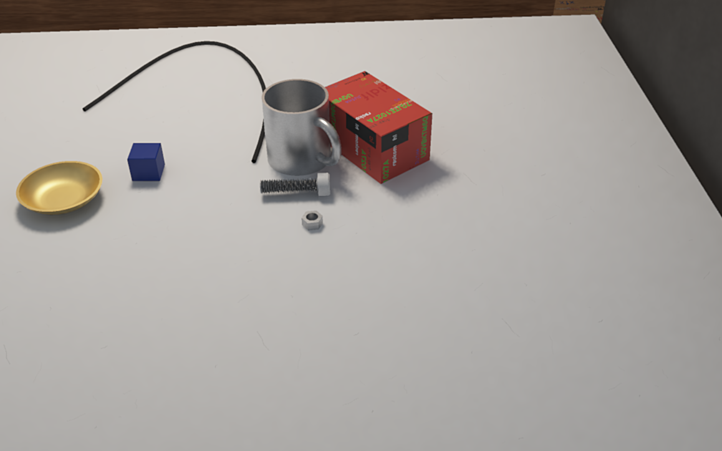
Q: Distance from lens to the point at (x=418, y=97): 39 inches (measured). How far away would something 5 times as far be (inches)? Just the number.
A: 195
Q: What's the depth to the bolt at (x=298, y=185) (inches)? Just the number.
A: 32.9
